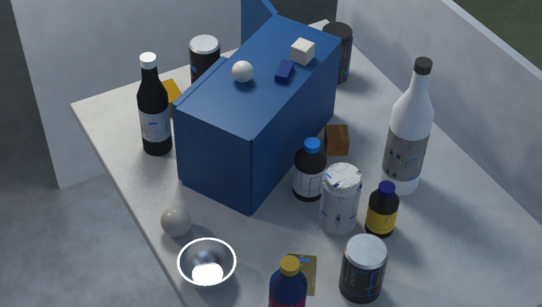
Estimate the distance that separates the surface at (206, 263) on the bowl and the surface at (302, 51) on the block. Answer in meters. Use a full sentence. The Euclidean distance from the surface at (206, 263) on the bowl to the surface at (302, 51) on the block measures 0.43 metres.
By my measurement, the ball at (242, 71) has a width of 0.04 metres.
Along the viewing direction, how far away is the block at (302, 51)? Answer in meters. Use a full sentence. Measured from the camera, the block at (302, 51) is 1.49 metres away.
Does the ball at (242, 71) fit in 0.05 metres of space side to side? Yes.
